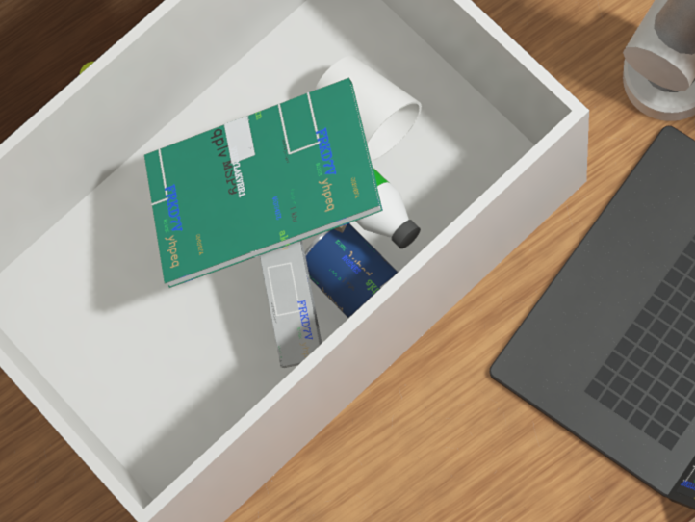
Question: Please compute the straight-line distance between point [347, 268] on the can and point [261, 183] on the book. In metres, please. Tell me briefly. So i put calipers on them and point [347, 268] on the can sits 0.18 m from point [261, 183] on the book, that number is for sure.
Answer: Straight line: 0.18 m.

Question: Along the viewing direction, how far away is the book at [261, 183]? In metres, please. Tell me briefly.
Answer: Depth: 2.52 m.

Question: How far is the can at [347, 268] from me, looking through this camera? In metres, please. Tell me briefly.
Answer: That's 2.58 m.

